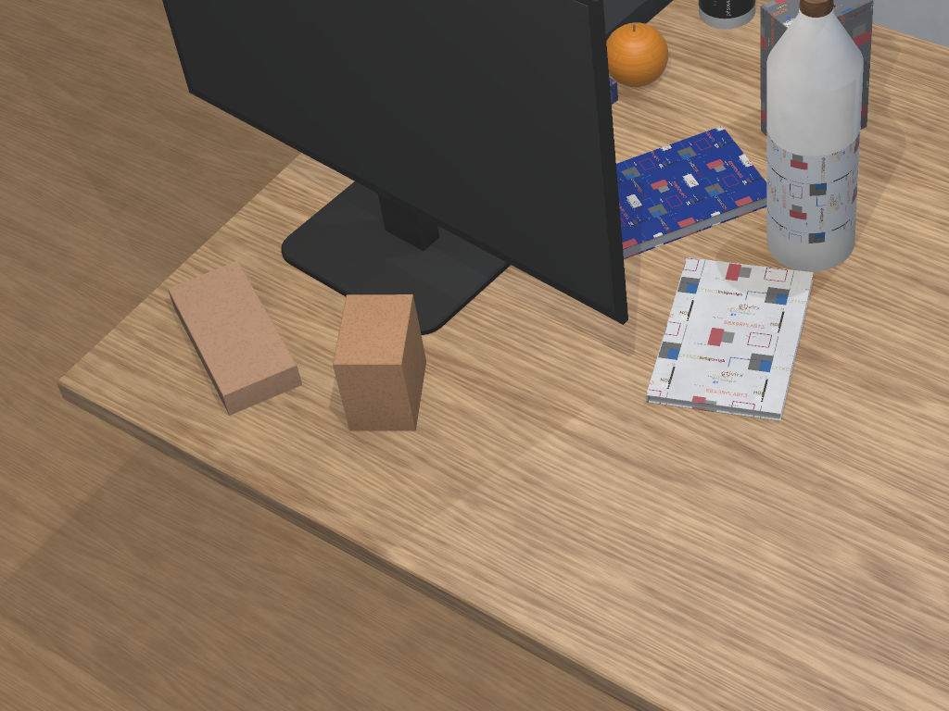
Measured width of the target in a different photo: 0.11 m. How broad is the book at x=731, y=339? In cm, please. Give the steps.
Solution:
Depth ≈ 181.4 cm
Edges: (667, 323), (795, 352)
Size in pixels = √((795 − 667)² + (352 − 323)²) = 131 px
Focal length ≈ 1870 px
Physical size = depth × size in pixels / focal length = 181.4 × 131 / 1870 = 12.7 cm
